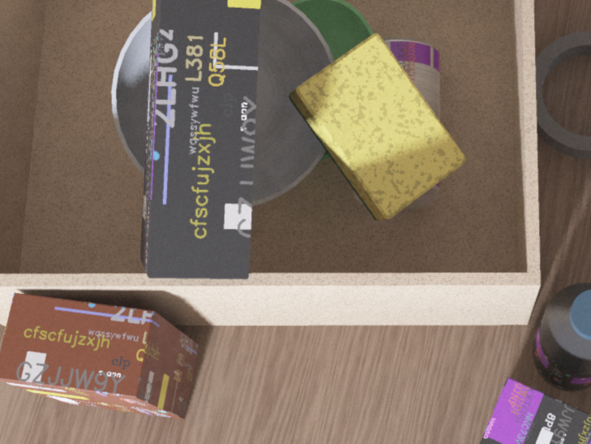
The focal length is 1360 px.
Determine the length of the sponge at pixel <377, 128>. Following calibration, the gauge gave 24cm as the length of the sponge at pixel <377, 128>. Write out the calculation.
Physical size = 24.0 cm (from the question)
Answer: 24.0 cm
